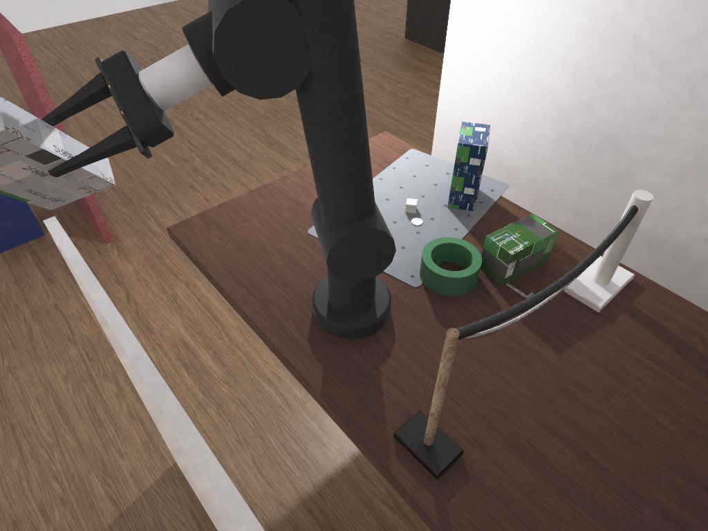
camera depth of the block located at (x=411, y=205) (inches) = 41.8
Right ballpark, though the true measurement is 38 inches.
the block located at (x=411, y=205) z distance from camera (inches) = 38
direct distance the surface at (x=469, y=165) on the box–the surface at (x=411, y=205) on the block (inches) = 5.1
